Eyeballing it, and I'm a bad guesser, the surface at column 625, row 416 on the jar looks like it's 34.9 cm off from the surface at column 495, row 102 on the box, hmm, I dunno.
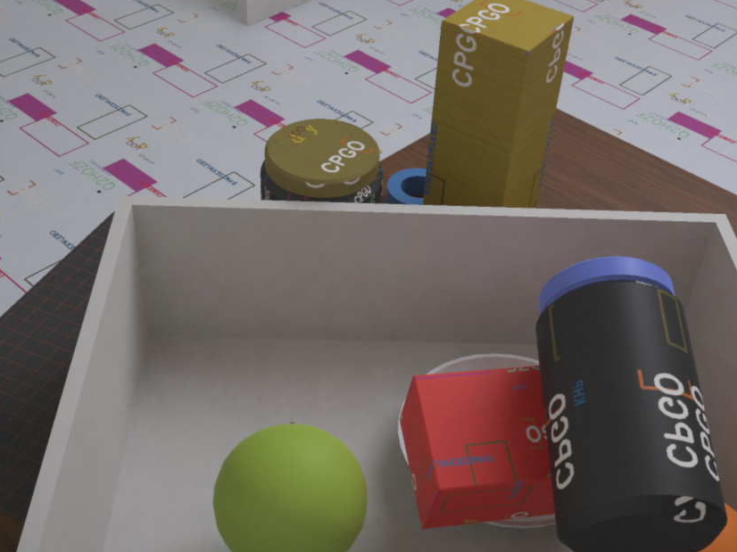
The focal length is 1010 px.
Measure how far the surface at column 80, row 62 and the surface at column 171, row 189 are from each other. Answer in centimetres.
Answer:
53.2 cm
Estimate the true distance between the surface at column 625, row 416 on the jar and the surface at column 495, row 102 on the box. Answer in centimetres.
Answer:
30.4 cm
